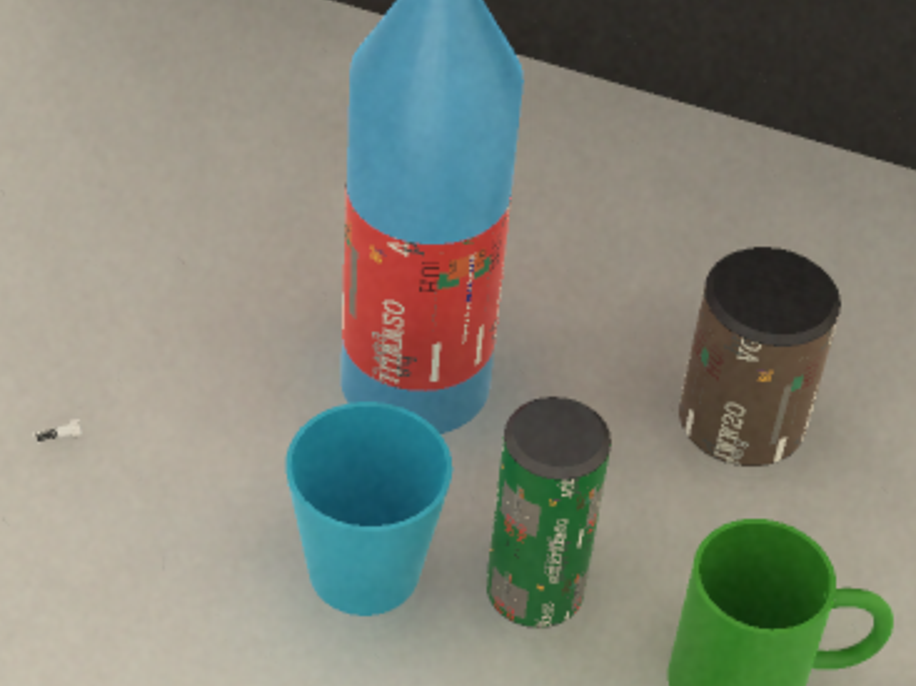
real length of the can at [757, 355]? That's around 4.9 inches.
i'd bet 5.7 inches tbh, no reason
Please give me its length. Around 4.9 inches, longest side.
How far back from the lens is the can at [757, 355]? 45.5 inches, roughly.
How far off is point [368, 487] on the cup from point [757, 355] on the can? Around 8.7 inches.
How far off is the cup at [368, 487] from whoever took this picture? Maybe 45.9 inches.
